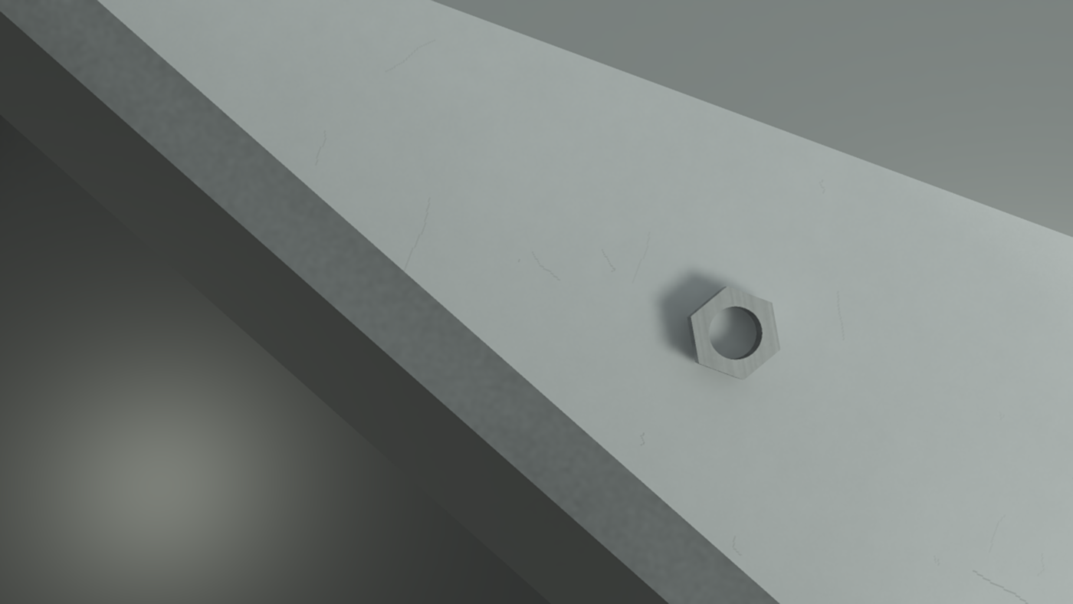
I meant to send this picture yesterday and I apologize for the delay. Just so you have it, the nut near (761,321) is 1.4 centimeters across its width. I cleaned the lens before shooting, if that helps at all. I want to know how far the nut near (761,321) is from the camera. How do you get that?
Actual span = 1.4 cm (from the question)
Edges: (688, 315), (779, 349)
Apparent span = sqrt((779 - 688)**2 + (349 - 315)**2) = 97 px
Focal length ~ 1460 px
Distance = focal length * actual span / apparent span = 1460 * 1.4 / 97 = 21.1 cm
